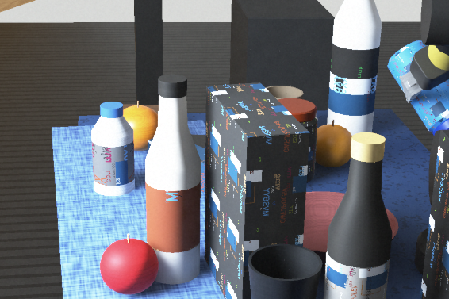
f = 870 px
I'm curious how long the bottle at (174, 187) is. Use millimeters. 235mm
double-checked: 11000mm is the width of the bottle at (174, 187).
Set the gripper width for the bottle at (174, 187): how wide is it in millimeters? I think there's been a mix-up: it looks like 58mm, not 11000mm.
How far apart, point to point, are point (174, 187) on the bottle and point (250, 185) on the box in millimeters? 128mm
